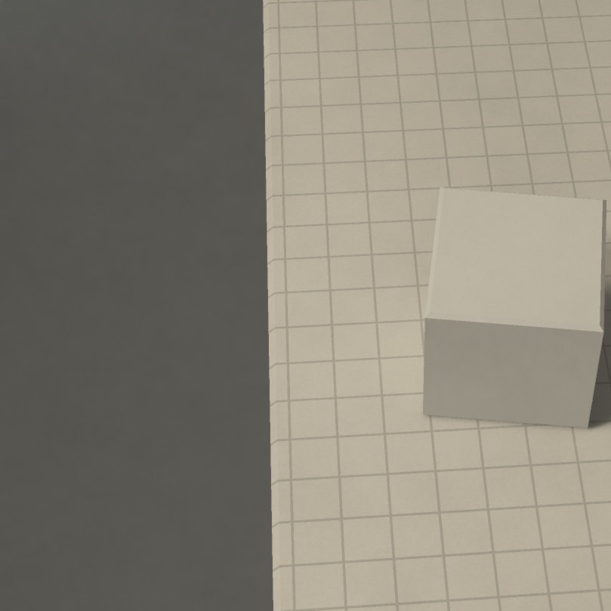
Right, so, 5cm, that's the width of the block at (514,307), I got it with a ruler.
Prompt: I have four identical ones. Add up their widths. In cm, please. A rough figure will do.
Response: 20cm

